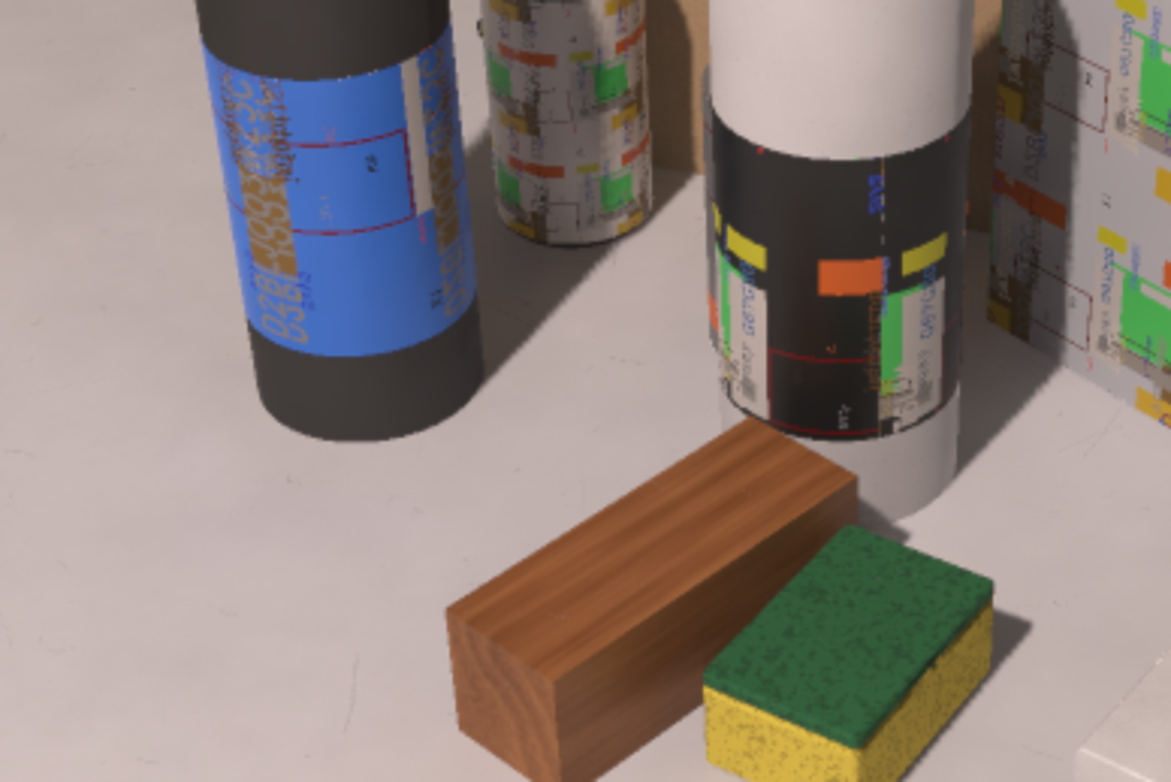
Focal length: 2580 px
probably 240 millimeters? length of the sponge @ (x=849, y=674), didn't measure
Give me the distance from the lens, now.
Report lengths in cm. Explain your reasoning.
True span ≈ 9.6 cm
Edges: (754, 779), (939, 560)
Apparent span = √((939 - 754)² + (779 - 560)²) = 287 px
Distance = focal length · true span / apparent span = 2580 · 9.6 / 287 = 86.3 cm
